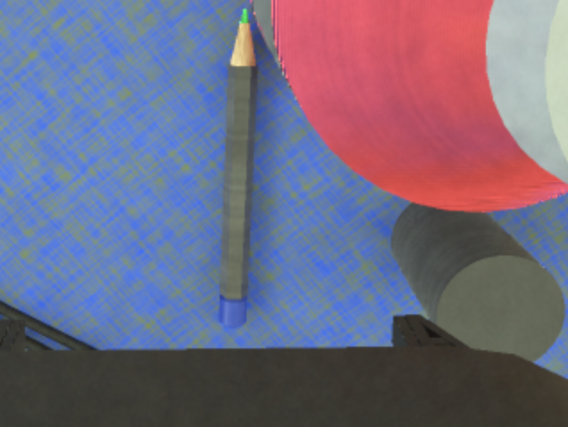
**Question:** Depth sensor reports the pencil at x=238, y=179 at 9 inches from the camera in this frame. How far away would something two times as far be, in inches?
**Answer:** 18 inches

